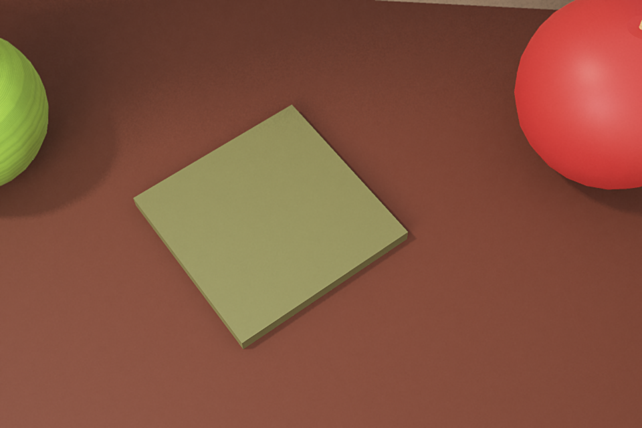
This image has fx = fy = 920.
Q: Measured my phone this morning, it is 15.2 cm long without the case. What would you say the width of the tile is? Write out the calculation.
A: Depth ≈ 36.1 cm
Edges: (187, 274), (347, 166)
Size in the image = √((347 - 187)² + (274 - 166)²) = 193 px
True size = depth × size in the image / focal length = 36.1 × 193 / 920 = 7.6 cm
